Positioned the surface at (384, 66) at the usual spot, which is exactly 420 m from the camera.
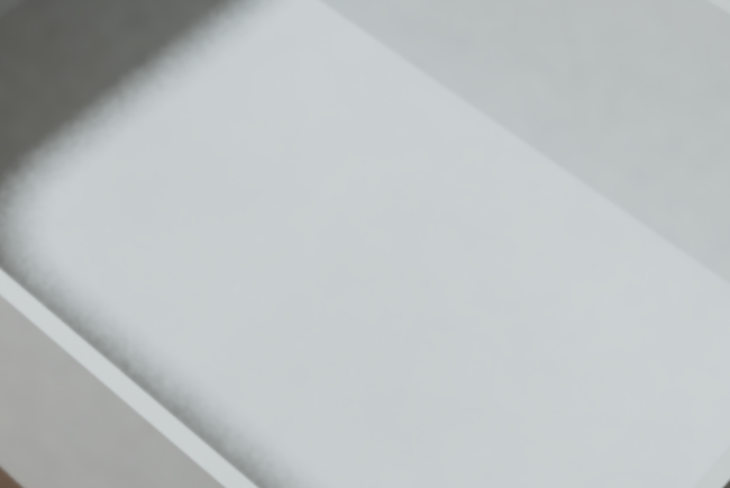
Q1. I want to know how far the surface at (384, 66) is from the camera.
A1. About 419 millimetres, going by the photo. Is 420 m a typo?

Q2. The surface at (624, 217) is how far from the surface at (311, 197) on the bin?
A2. 68 millimetres or so.

